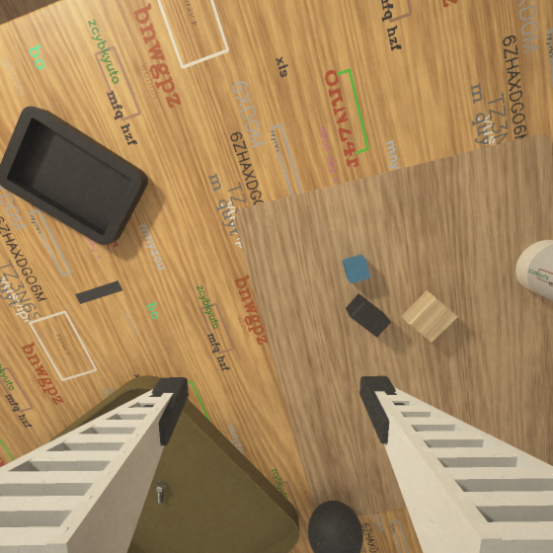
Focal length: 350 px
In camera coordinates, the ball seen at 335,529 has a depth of 0.341 metres.
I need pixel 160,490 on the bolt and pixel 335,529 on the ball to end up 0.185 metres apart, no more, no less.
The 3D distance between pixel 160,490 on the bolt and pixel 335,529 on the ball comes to 0.184 metres.
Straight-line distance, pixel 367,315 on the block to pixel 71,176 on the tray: 0.274 metres.
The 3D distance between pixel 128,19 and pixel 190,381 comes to 0.31 metres.
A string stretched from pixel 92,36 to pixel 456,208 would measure 0.319 metres.
